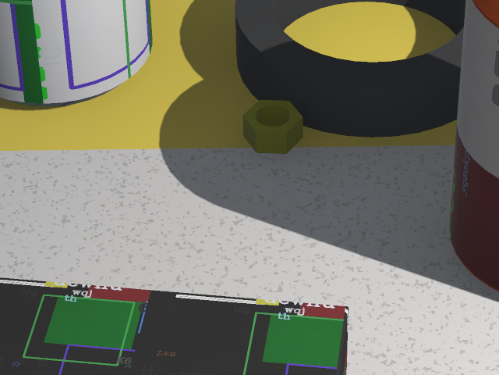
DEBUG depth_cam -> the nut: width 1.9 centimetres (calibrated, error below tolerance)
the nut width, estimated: 1.9 centimetres
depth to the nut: 57.1 centimetres
